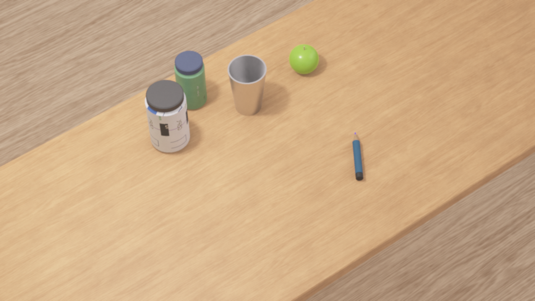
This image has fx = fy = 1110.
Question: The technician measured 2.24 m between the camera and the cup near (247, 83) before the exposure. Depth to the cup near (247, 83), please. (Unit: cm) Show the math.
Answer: Depth = 224.0 cm, as given
Answer: 224.0 cm
